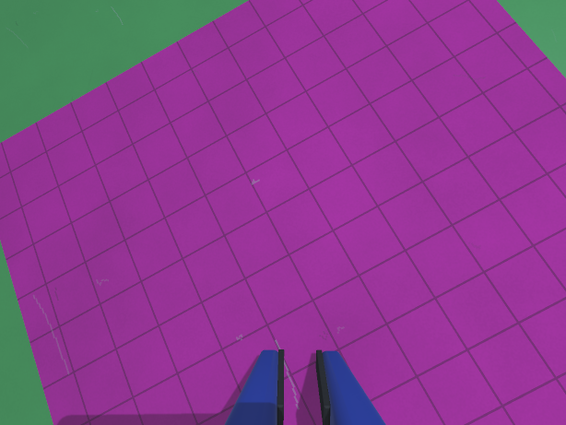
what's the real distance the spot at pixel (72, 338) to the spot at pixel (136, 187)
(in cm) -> 6.3 centimetres
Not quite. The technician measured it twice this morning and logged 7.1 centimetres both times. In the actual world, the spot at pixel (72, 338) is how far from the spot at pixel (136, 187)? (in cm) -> 7.1 centimetres
